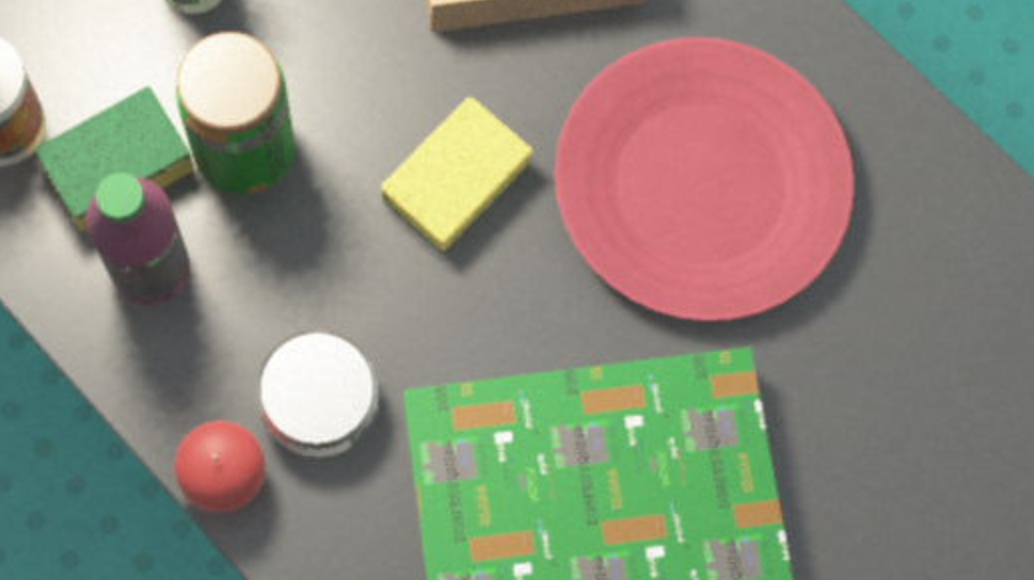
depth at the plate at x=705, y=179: 1.51 meters
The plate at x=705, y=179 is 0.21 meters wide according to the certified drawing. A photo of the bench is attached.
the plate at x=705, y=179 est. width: 0.21 meters
